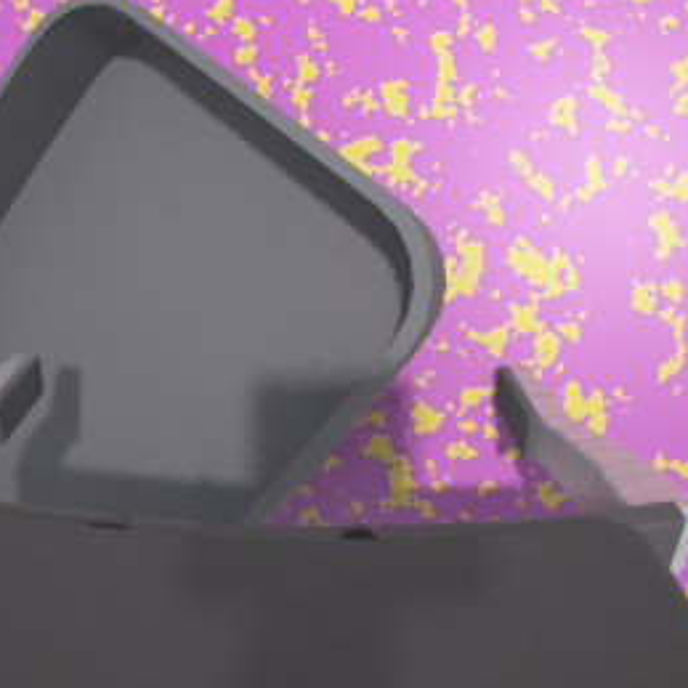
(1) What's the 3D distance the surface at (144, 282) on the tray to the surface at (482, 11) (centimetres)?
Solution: 11.5
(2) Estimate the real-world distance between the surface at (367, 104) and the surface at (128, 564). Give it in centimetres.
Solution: 12.8
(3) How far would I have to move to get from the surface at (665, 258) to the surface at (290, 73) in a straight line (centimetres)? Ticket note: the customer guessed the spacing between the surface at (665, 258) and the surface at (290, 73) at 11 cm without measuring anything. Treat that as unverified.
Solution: 10.7
